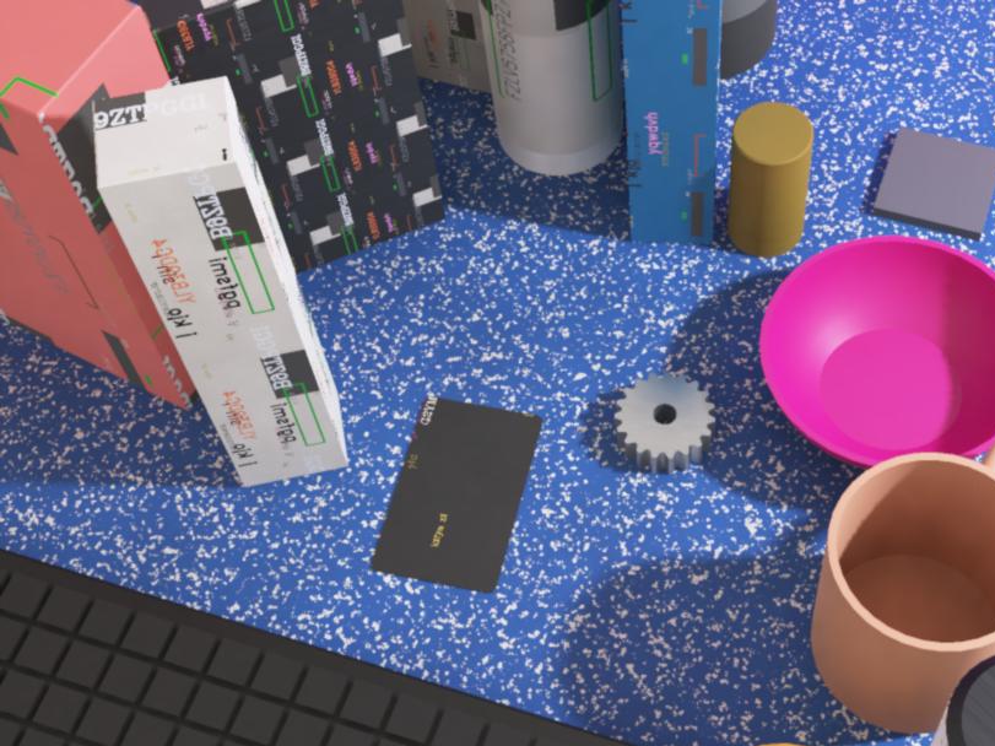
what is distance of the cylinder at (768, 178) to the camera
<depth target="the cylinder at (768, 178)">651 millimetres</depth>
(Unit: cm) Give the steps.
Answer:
Depth = 65.1 cm (given)
Answer: 65.1 cm
